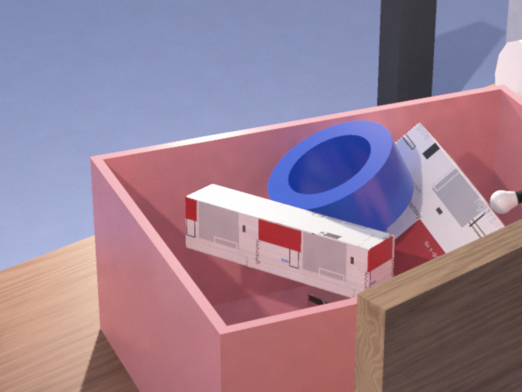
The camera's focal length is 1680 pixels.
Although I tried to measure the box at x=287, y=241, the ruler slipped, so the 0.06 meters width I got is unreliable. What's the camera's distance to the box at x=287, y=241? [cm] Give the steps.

True size ~ 5.7 cm
Edge pixels: (278, 276), (297, 208)
Size in pixels = sqrt((297 - 278)**2 + (276 - 208)**2) = 71 px
Distance from the camera = focal length * true size / size in pixels = 1680 * 5.7 / 71 = 134.9 cm
